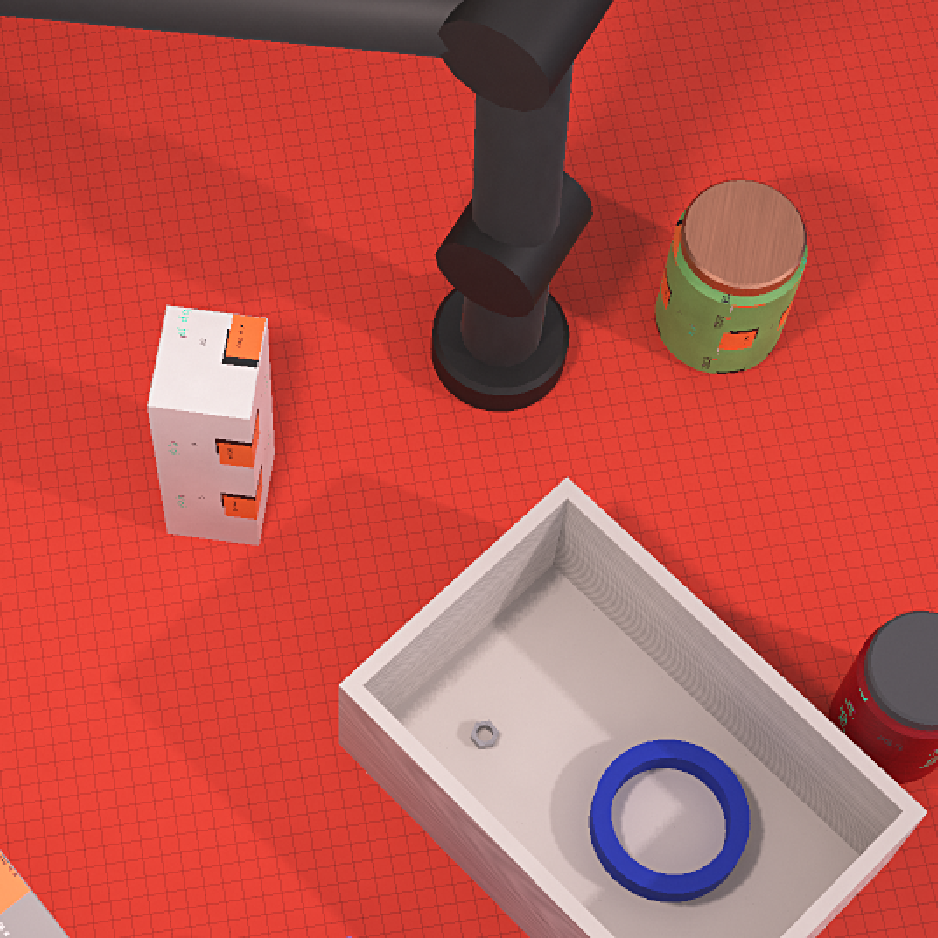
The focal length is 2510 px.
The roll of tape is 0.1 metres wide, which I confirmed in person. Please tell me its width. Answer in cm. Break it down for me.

Physical size ≈ 10.0 cm (given)
There's nothing to calculate: the width is 10.0 cm.
